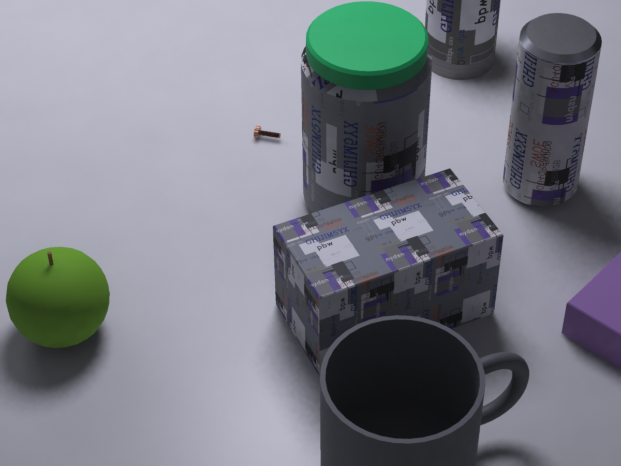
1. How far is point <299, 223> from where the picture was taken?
It's roughly 873 mm from the lens.
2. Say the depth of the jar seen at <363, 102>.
Estimated at 882 mm.
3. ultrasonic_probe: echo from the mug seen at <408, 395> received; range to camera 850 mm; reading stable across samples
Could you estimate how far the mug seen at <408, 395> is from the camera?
The depth is 850 mm.
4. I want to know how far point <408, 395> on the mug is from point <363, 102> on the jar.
Straight line: 185 mm.
